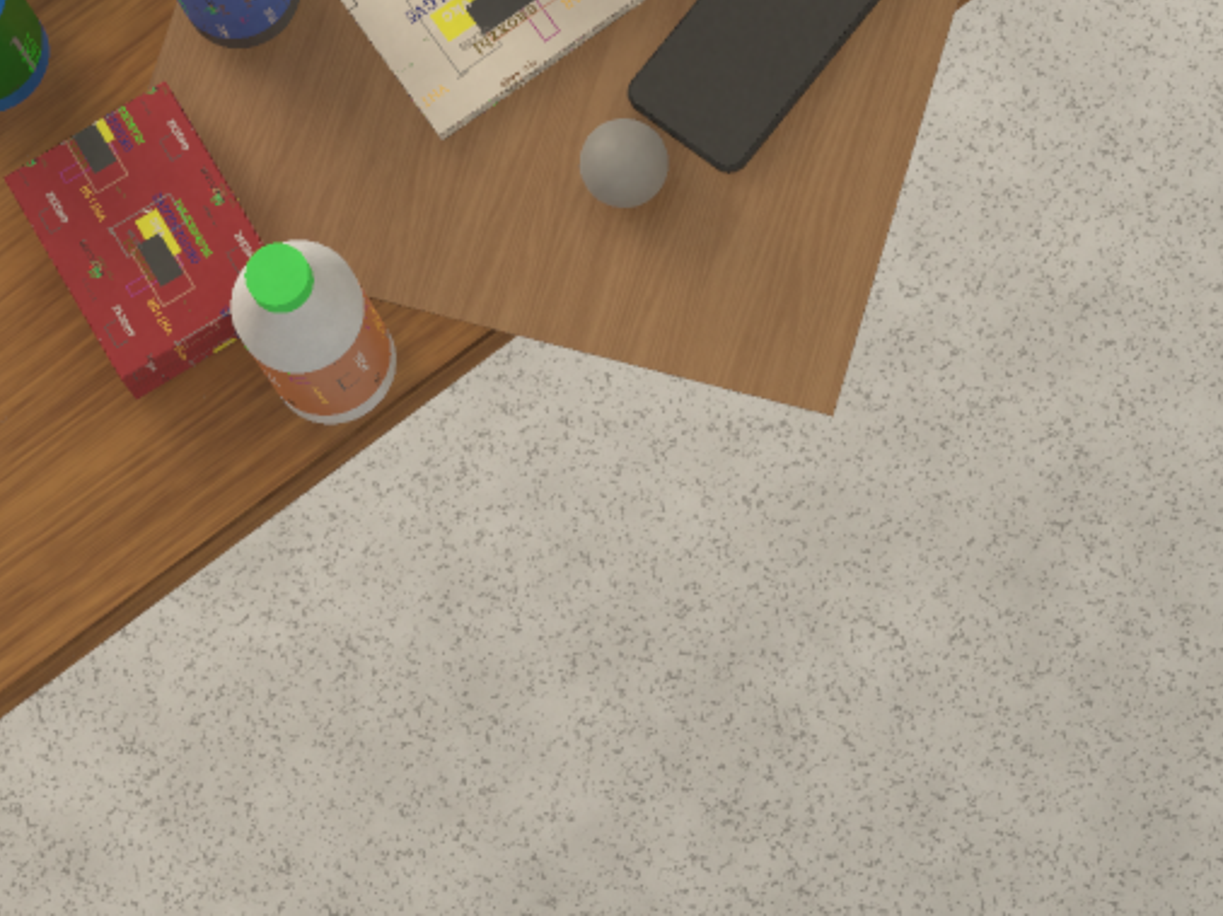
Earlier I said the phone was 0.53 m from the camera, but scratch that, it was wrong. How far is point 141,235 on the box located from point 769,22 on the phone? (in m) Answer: 0.32 m
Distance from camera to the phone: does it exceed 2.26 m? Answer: yes
